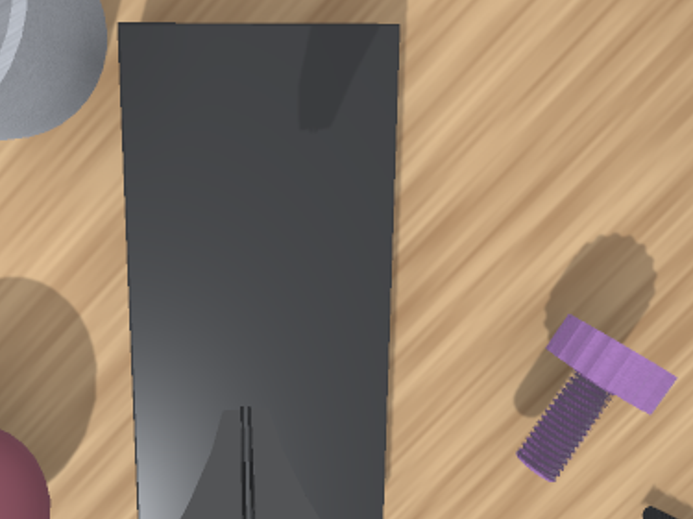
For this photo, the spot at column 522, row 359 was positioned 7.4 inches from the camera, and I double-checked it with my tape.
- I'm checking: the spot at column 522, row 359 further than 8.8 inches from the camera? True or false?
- false
